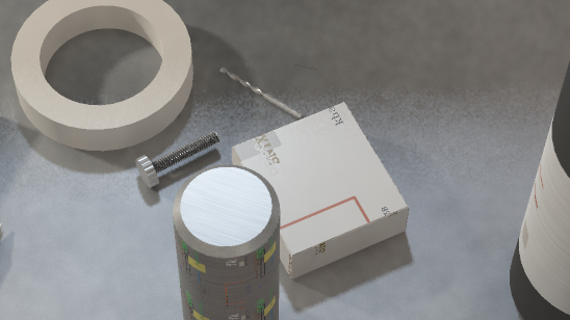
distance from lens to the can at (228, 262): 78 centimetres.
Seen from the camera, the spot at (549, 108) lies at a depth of 99.5 centimetres.
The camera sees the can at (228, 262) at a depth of 78 centimetres.
